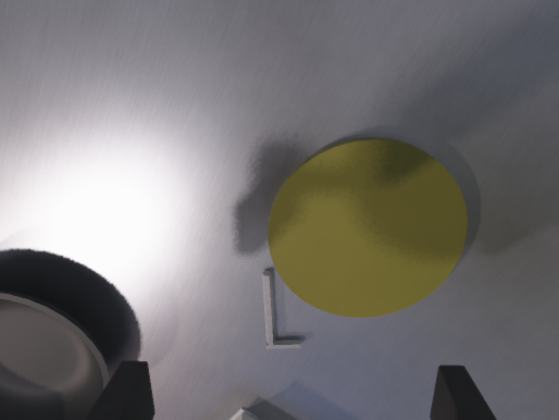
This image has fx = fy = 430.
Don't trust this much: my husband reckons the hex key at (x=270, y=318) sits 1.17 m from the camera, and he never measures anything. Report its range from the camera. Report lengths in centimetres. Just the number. 20.1
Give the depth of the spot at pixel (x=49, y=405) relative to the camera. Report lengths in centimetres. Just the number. 22.2
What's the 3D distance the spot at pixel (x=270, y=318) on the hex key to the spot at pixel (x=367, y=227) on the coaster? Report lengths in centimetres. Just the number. 6.3
